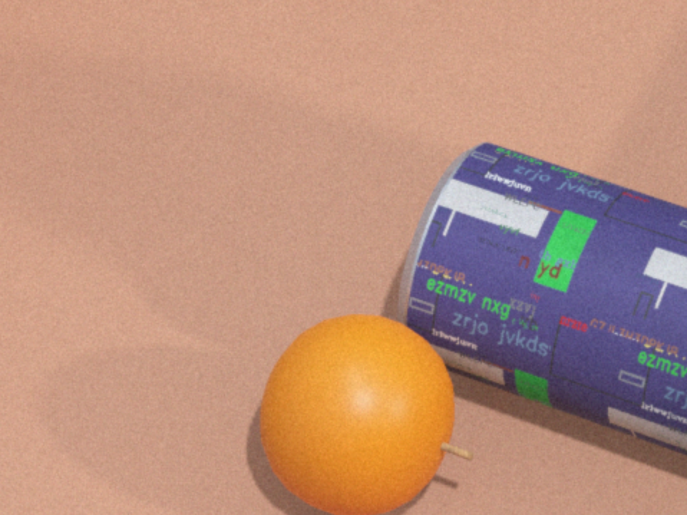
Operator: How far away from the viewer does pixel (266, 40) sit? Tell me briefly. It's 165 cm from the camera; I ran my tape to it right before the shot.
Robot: 165 cm.
